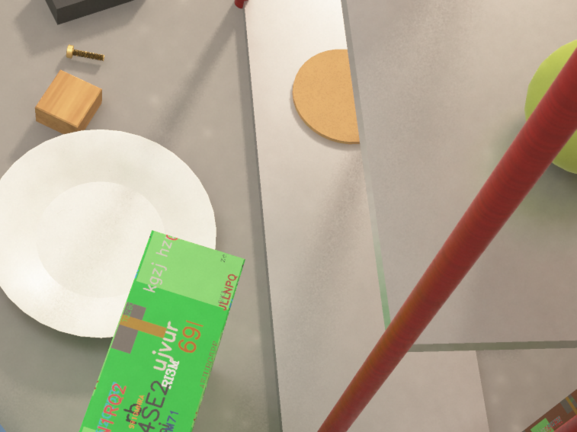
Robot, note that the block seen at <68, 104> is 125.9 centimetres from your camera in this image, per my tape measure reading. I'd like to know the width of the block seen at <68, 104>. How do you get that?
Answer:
Distance = 125.9 cm (as stated)
Edge pixels: (44, 93), (92, 116)
Apparent size = √((92 − 44)² + (116 − 93)²) = 53 px
Focal length ≈ 1110 px
Real size = distance × apparent size ÷ focal length = 125.9 × 53 ÷ 1110 = 6.0 cm
